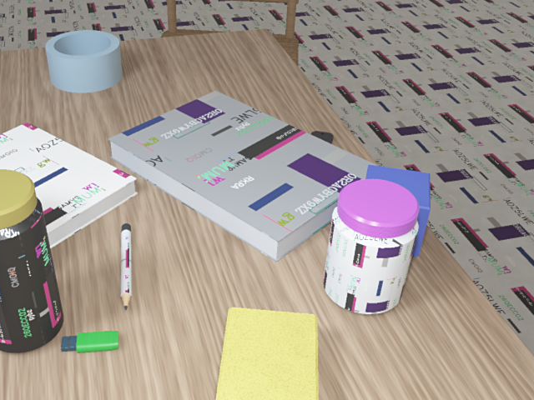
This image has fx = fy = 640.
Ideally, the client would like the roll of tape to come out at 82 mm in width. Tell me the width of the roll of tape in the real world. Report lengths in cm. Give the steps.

Distance from the camera: about 84.7 cm
Endpoints: (48, 64), (120, 58)
Apparent size = sqrt((120 - 48)^2 + (64 - 58)^2) = 72 px
Actual size = distance from the camera * apparent size / focal length = 84.7 * 72 / 640 = 9.5 cm
